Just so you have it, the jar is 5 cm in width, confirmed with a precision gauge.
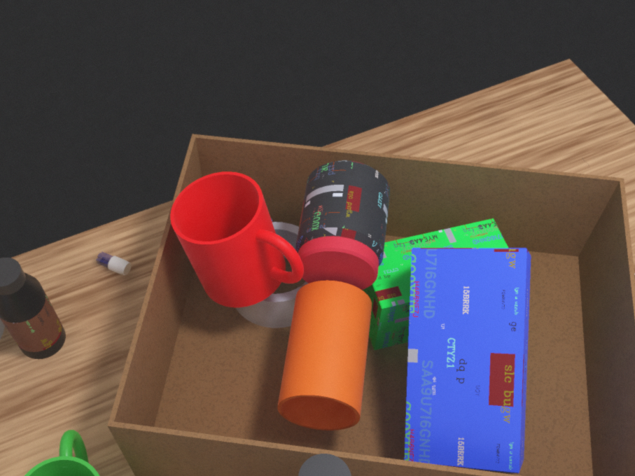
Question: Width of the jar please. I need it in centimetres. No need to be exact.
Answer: 5 cm

